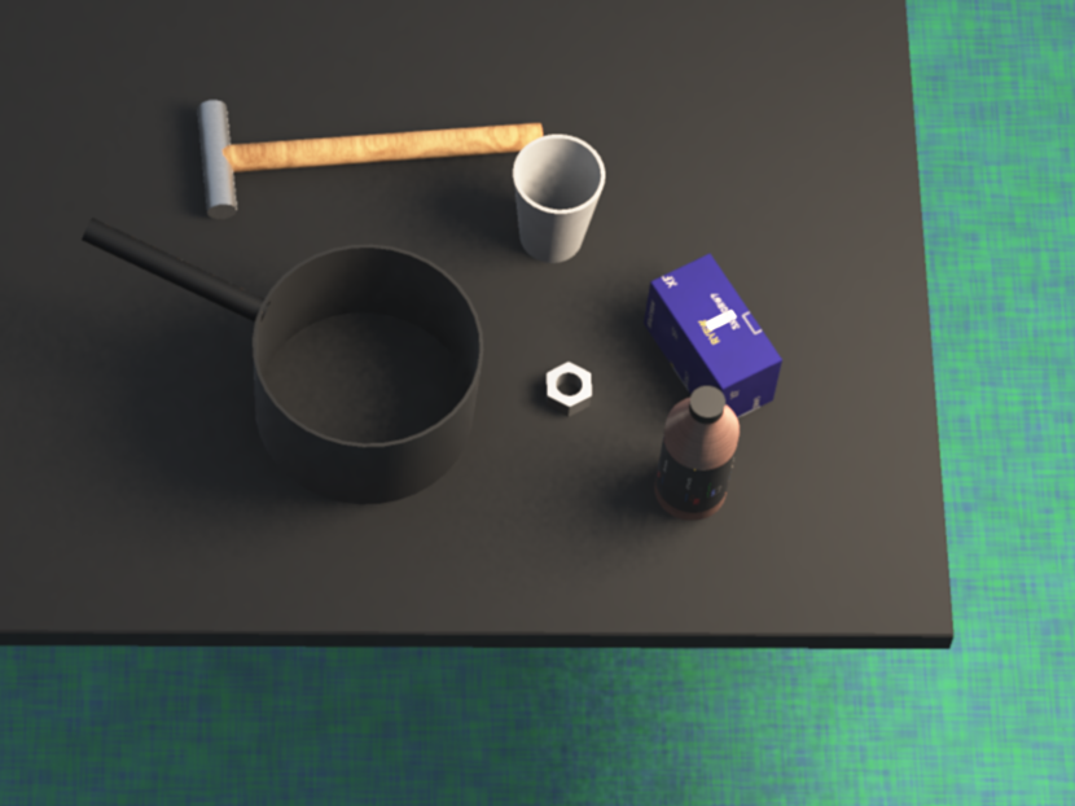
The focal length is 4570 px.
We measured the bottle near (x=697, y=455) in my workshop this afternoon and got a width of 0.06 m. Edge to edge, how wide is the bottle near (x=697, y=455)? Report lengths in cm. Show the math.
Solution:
Actual size = 6.0 cm (as stated)
So the width is 6.0 cm.
